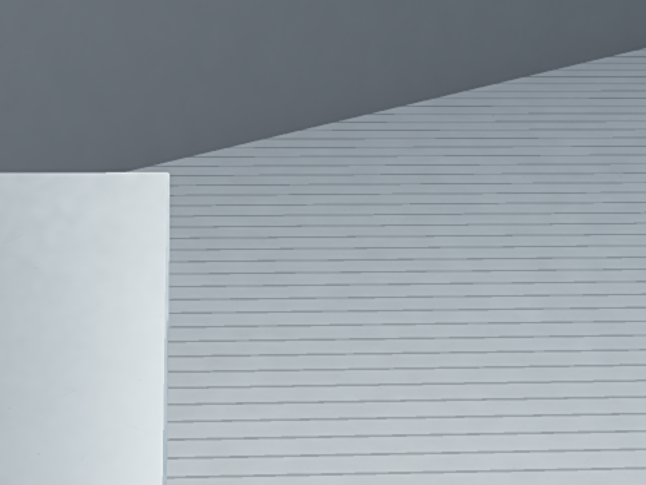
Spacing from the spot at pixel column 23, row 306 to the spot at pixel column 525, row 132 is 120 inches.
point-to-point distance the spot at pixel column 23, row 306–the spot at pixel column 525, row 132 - 120 inches
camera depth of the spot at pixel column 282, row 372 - 121.5 inches
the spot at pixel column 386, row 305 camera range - 131.6 inches
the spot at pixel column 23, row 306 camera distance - 50.8 inches
